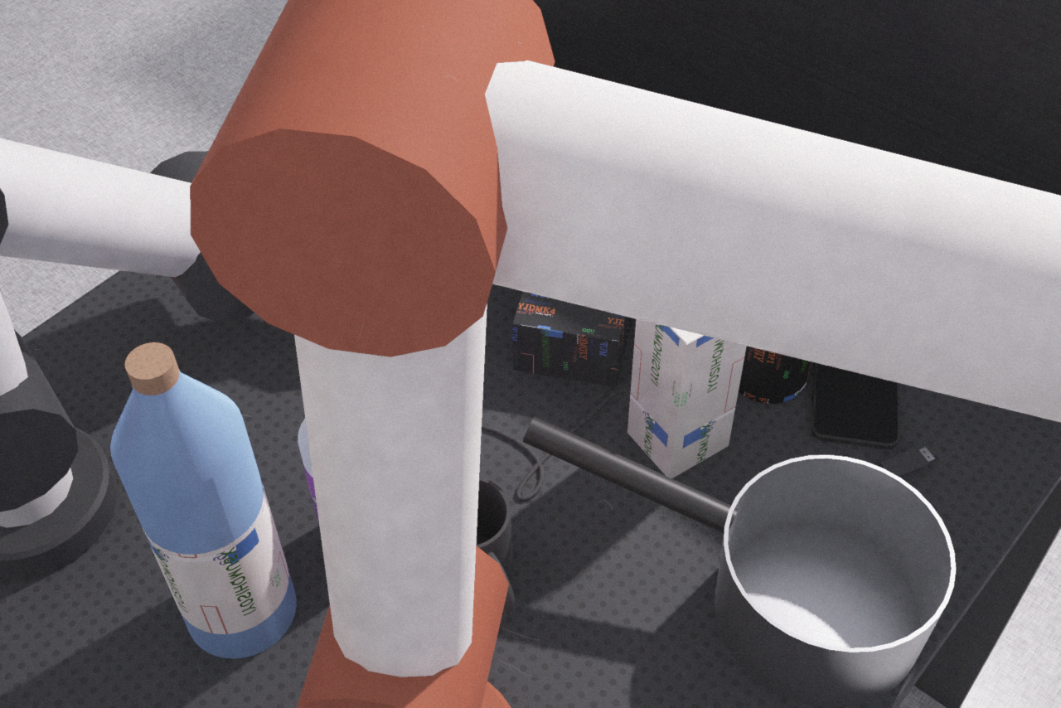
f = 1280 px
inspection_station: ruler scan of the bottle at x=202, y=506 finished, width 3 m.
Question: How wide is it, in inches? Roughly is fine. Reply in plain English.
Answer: I think there's been a mix-up: it looks like 3 in, not 3 m.

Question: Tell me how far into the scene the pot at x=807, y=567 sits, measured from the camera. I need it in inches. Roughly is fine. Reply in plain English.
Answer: 41 in.

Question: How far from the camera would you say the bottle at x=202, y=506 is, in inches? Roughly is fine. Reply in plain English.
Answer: Its depth is about 33 in.

